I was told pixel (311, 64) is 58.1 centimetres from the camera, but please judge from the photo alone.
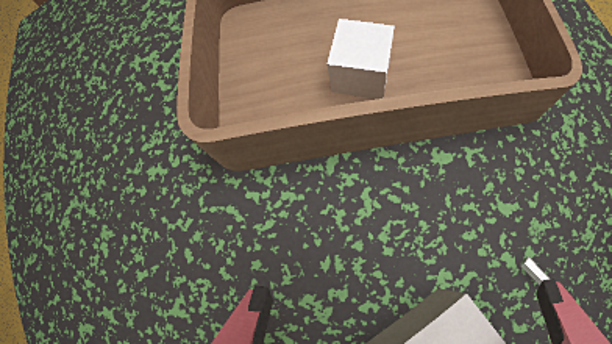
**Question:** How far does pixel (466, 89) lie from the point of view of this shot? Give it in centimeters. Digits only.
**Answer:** 16.3

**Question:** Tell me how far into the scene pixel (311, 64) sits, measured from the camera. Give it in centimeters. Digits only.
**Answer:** 23.4

